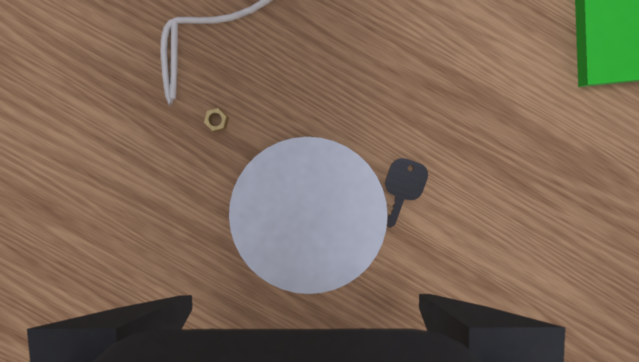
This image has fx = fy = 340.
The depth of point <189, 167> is 8.8 in.
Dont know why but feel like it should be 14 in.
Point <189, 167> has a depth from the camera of 8.8 in.
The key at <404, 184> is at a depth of 8.6 in.
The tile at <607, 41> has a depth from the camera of 8 in.
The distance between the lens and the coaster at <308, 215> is 8.7 in.
